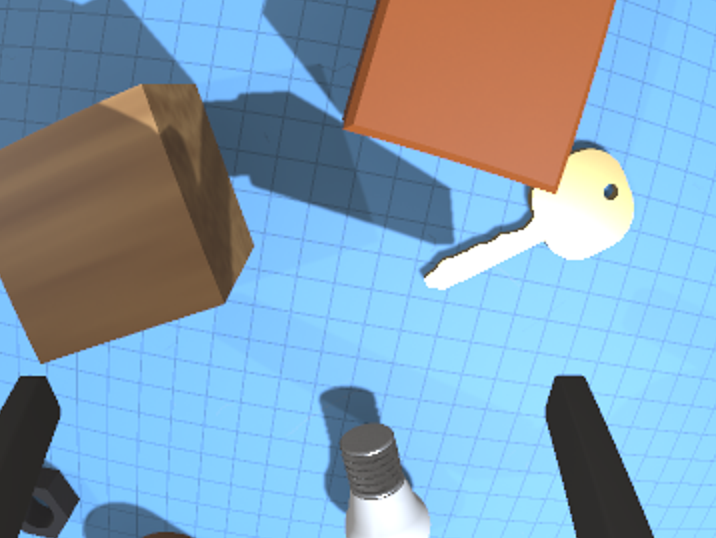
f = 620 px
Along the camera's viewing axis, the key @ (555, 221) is 14 cm out.
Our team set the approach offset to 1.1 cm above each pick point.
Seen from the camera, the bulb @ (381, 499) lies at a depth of 14.3 cm.
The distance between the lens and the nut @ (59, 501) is 15.3 cm.
